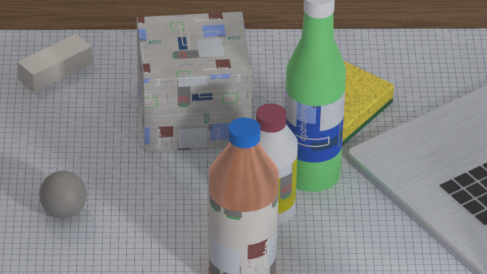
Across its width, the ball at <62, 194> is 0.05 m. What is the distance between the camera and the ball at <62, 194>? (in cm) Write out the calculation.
Physical size ≈ 5.0 cm (from the question)
Opposite edges: (39, 194), (86, 194)
Apparent size = 86 - 39 = 47 px
Focal length ≈ 2460 px
Depth = focal length * physical size / apparent size = 2460 * 5.0 / 47 = 261.7 cm
